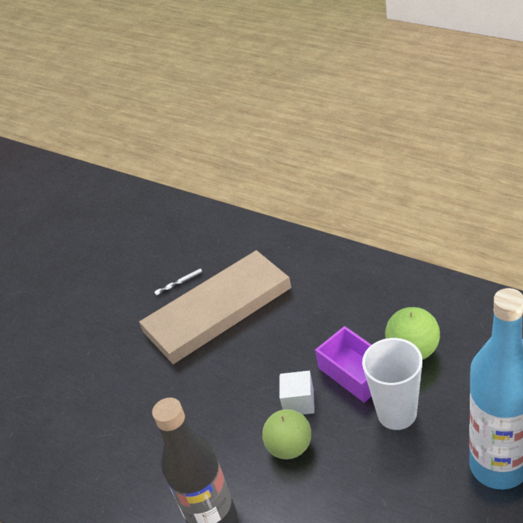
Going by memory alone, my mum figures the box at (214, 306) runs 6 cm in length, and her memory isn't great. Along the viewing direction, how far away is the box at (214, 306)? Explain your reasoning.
Real size ≈ 22.2 cm
Endpoints: (154, 343), (275, 266)
Size in the image = √((275 − 154)² + (343 − 266)²) = 143 px
Focal length ≈ 810 px
Depth = focal length × real size / size in the image = 810 × 22.2 / 143 = 125.7 cm
